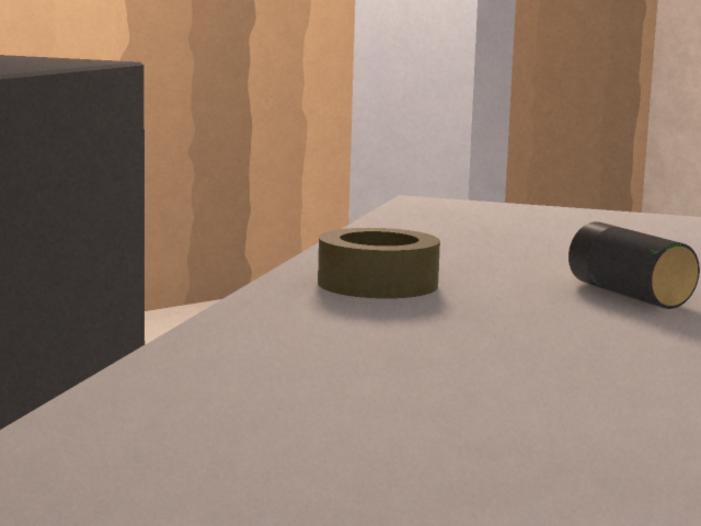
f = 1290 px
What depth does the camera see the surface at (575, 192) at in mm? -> 4502 mm
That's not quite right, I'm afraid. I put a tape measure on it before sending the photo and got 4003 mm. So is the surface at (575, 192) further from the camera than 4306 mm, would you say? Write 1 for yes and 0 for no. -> 0
